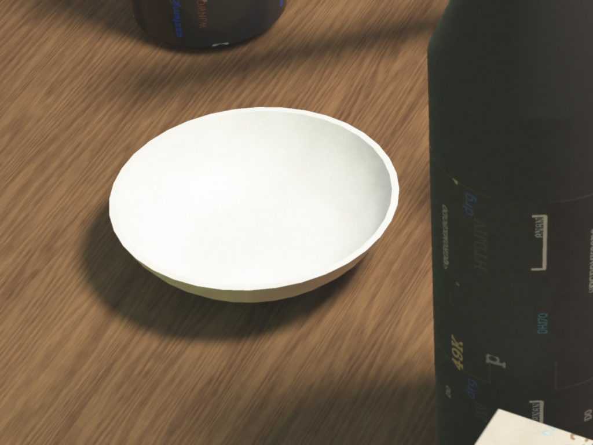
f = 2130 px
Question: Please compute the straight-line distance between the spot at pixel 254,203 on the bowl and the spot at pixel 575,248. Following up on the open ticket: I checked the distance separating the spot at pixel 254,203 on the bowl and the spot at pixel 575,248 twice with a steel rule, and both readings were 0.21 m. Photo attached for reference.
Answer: 0.21 m

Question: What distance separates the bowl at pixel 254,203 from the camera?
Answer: about 0.797 m

